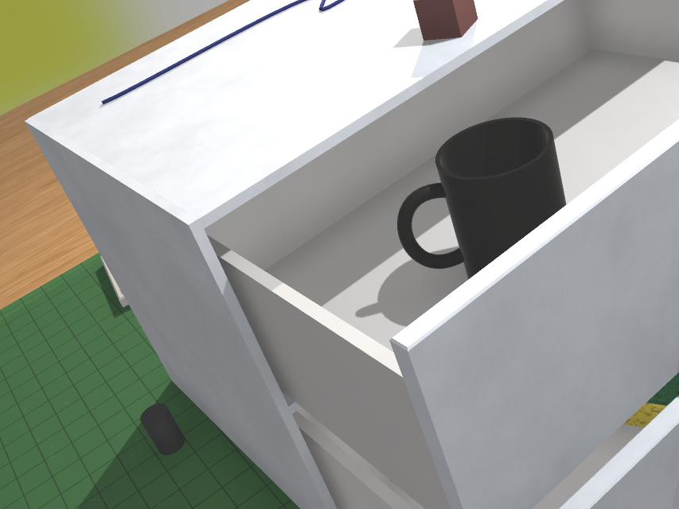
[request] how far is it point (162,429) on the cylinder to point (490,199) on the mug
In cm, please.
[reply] Approximately 40.1 cm
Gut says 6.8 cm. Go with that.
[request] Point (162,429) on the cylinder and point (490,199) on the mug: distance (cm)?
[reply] Approximately 40.1 cm
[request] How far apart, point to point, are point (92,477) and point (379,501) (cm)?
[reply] Approximately 37.4 cm
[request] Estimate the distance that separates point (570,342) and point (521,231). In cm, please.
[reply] Approximately 13.9 cm
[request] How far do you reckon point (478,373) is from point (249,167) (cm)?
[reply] Approximately 20.1 cm
